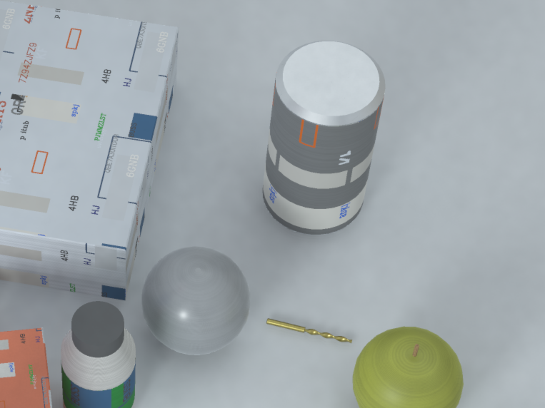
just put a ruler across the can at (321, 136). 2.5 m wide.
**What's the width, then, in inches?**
2.5 m can't be right. It looks like about 2.5 inches.

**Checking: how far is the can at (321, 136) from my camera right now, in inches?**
Looks like 43.3 inches.

